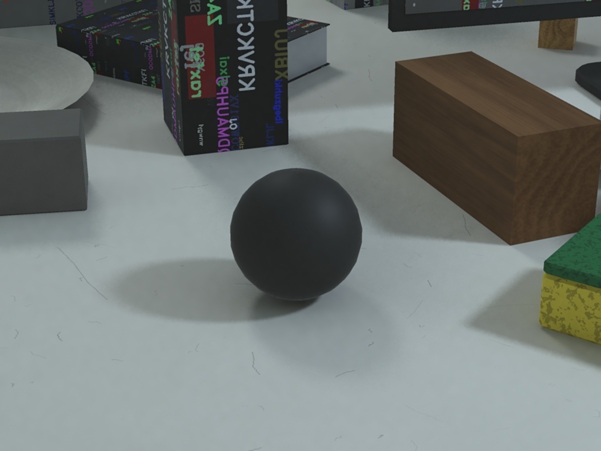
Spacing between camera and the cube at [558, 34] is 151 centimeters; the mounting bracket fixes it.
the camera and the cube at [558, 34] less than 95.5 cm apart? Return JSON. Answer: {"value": false}
